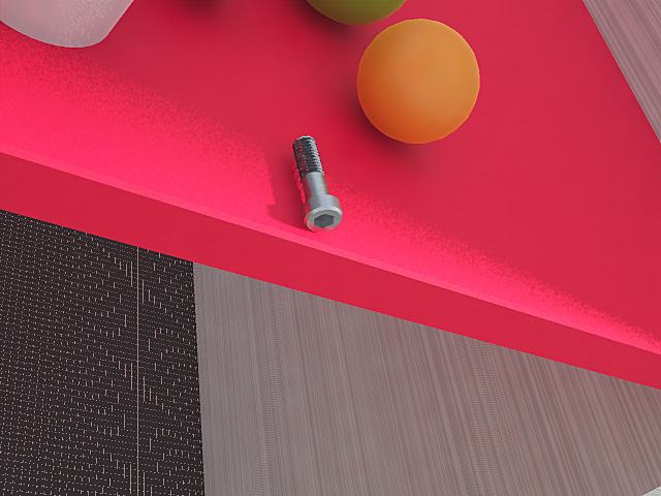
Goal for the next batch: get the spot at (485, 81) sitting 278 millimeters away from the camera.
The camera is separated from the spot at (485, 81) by 514 millimeters.
